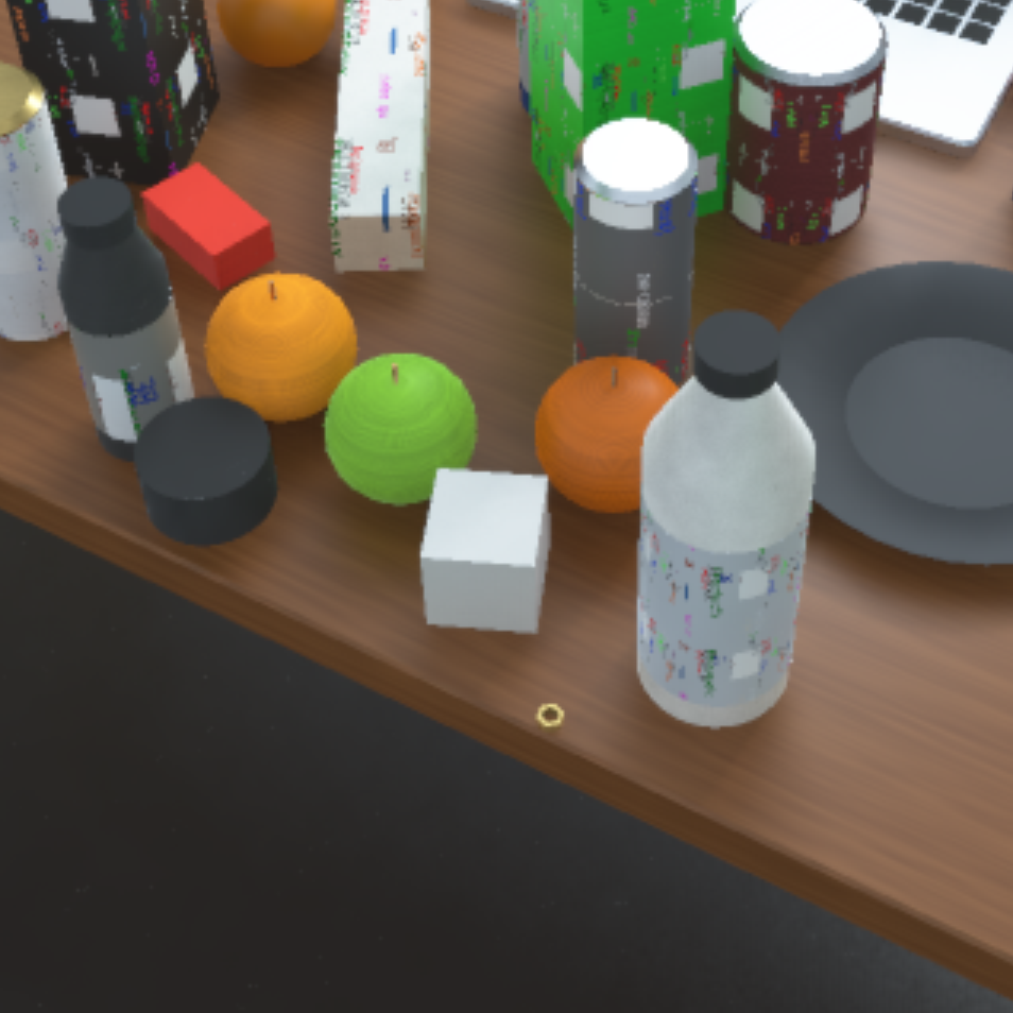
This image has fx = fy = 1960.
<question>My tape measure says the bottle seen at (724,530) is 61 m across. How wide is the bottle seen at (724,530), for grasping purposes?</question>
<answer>Roughly 61 mm. The 61 m figure must have the wrong number or unit.</answer>
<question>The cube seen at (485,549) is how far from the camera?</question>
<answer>791 mm</answer>
